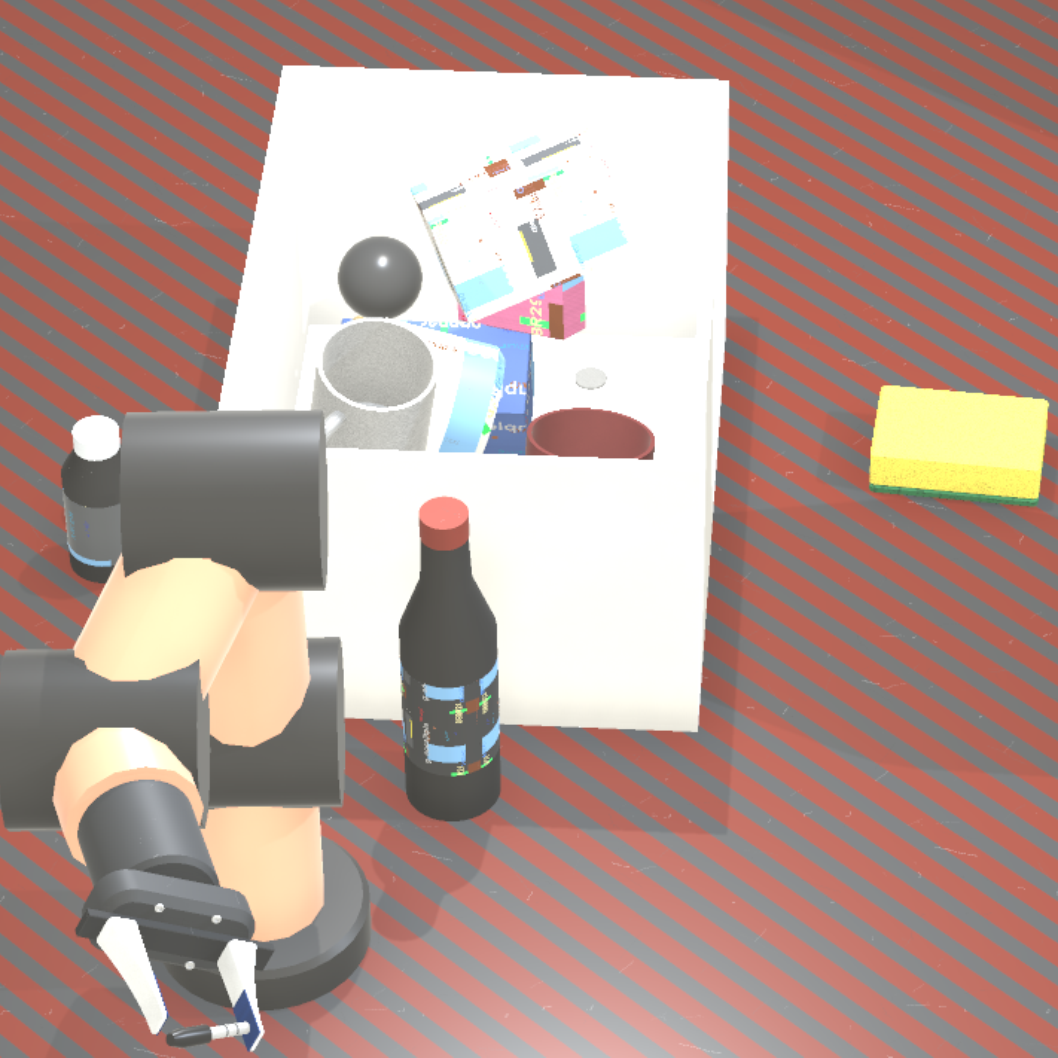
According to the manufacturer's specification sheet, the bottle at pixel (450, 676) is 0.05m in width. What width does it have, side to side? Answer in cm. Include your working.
Real span = 5.0 cm (as stated)
So the width is 5.0 cm.
